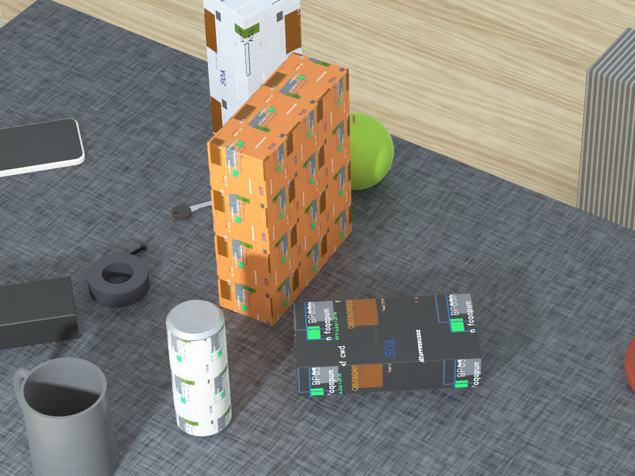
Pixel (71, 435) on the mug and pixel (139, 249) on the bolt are 34 centimeters apart.
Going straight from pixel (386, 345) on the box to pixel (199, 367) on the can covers 20 centimeters.
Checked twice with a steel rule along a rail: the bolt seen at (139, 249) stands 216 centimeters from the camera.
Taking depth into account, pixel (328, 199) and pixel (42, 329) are 31 centimeters apart.
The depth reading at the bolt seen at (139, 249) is 216 centimeters.
